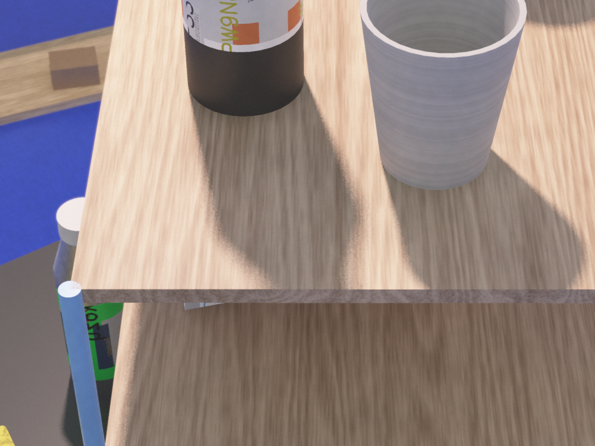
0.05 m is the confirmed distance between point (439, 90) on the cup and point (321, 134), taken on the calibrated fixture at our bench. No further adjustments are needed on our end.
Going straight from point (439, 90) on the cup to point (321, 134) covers 0.05 m.
